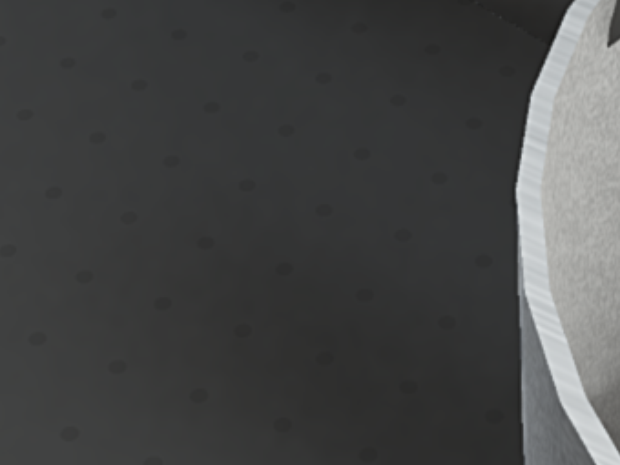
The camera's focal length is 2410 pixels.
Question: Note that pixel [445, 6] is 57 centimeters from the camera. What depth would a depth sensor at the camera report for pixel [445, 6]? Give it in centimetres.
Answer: 57 centimeters.

